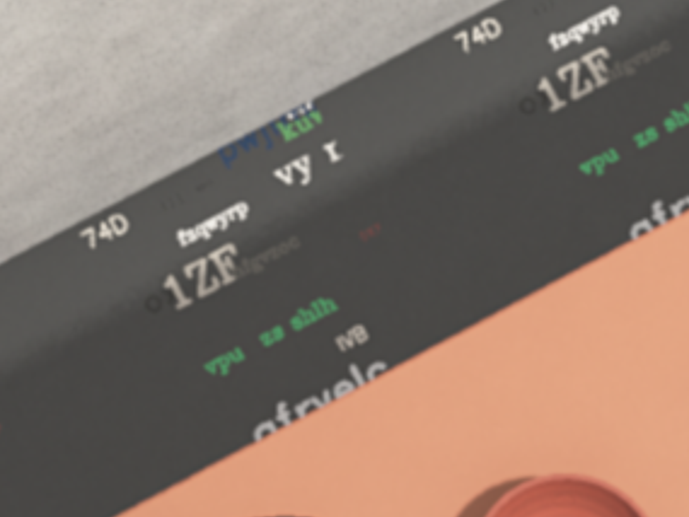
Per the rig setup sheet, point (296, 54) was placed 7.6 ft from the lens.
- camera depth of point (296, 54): 7.6 ft.
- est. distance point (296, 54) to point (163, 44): 0.7 ft.
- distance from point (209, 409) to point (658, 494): 2.8 ft.
